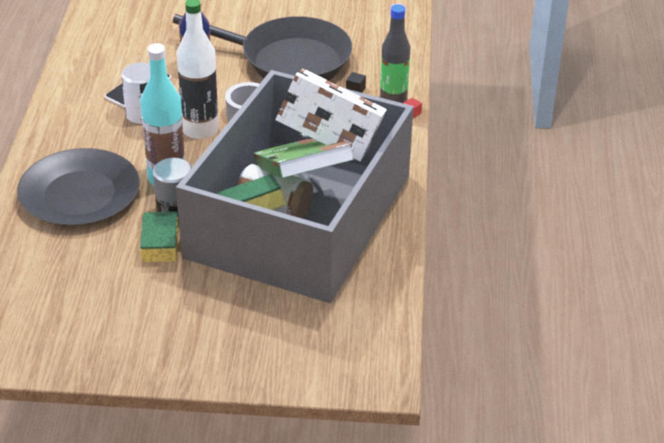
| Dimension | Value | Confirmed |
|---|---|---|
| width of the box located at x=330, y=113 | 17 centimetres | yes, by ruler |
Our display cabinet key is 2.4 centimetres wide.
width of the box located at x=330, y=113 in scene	17 centimetres
